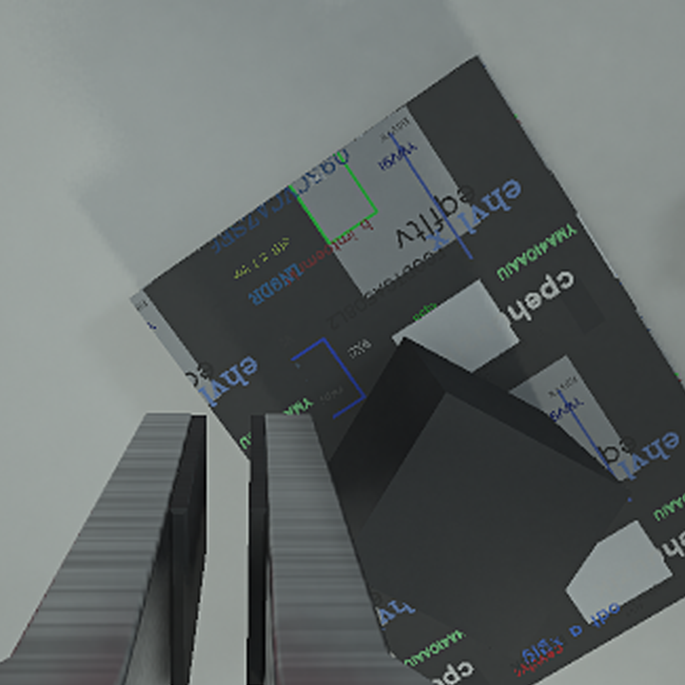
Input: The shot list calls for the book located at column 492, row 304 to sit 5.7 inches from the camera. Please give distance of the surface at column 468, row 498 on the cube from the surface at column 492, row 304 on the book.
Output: 2.7 inches
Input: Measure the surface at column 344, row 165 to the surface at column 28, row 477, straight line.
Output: 6.3 inches
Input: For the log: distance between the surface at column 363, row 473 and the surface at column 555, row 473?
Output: 1.9 inches
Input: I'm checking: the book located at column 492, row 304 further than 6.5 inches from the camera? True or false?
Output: true
